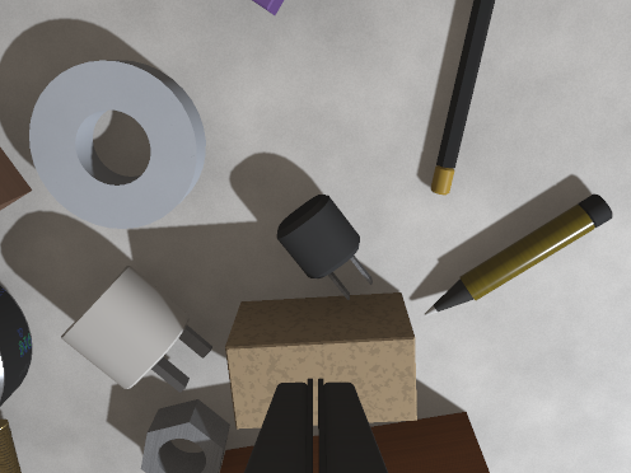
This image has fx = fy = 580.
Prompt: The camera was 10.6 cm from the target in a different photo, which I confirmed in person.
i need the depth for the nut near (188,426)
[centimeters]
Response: 28.2 cm

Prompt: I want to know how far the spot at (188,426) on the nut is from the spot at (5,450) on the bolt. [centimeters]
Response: 10.3 cm

